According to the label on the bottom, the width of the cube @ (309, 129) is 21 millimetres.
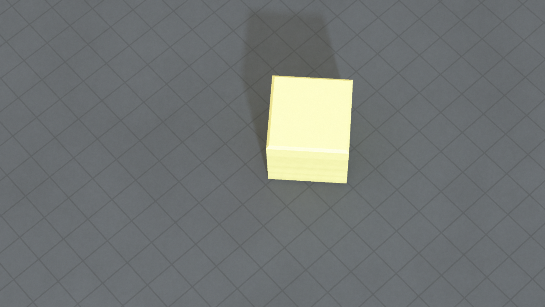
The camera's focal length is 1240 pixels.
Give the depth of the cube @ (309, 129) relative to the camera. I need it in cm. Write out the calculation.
Physical span = 2.1 cm, as given
Opposite edges: (267, 127), (349, 131)
Span in the image = √((349 − 267)² + (131 − 127)²) = 82 px
Distance from the camera = focal length × physical span / span in the image = 1240 × 2.1 / 82 = 31.8 cm
